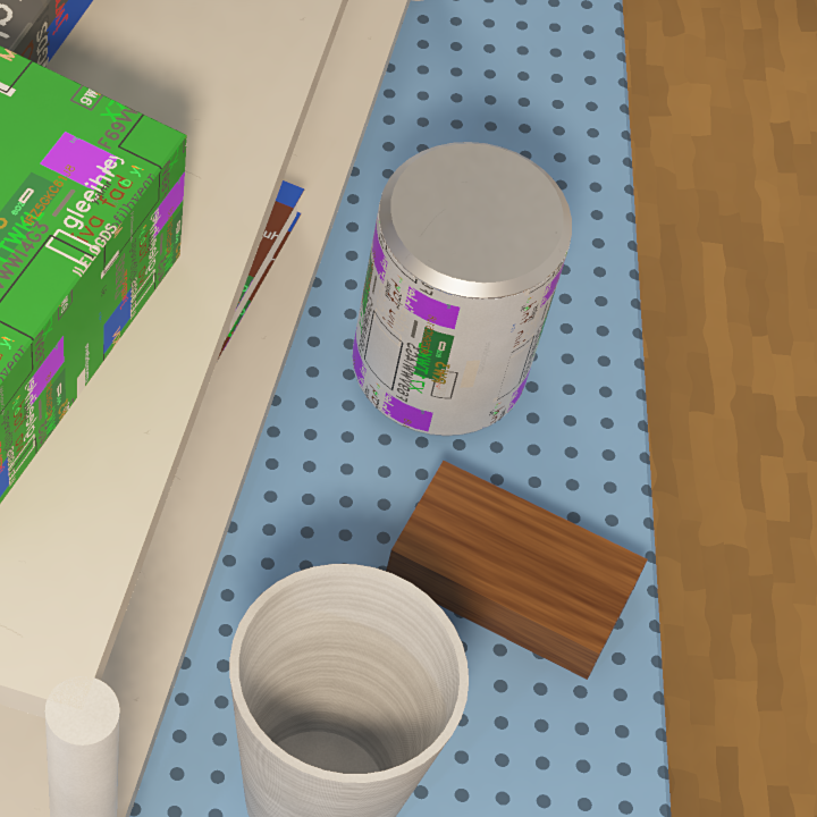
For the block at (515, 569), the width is 5.2 centimeters.
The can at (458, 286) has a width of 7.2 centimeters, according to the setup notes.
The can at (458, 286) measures 7.2 centimeters across.
